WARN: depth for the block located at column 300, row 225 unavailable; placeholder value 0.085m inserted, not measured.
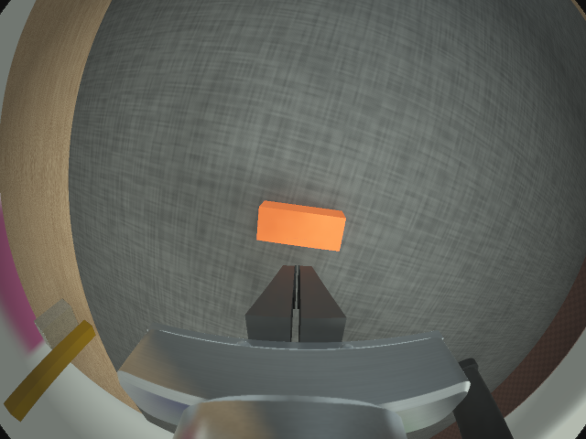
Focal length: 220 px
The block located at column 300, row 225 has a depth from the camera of 0.193m.
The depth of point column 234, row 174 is 0.208m.
